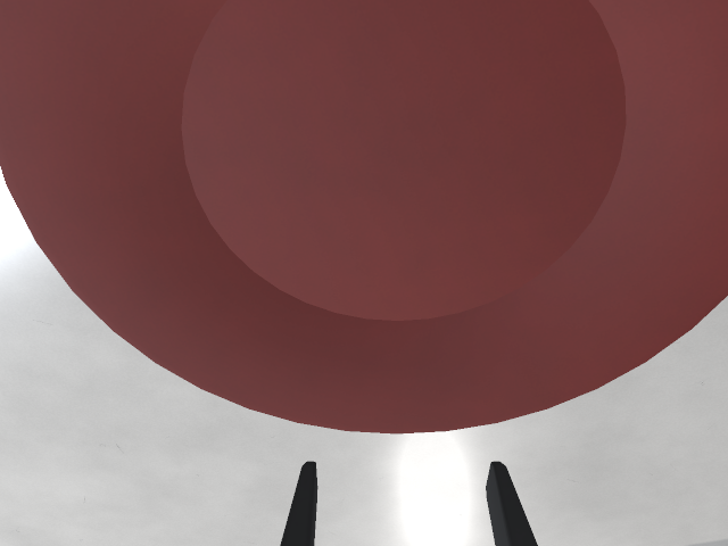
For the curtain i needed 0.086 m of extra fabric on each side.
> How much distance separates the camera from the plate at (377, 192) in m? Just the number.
0.193
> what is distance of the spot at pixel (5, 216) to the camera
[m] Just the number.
0.205
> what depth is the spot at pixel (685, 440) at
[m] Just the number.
0.273
